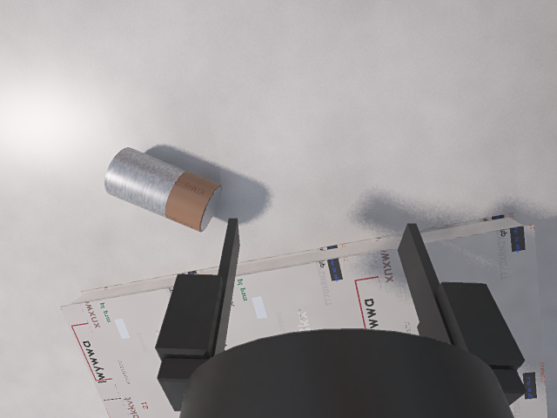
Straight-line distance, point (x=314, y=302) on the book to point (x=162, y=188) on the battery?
About 9.3 cm.
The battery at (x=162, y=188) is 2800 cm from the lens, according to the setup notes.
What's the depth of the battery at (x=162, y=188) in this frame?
About 16 cm, going by the photo. Is 2800 cm a typo?
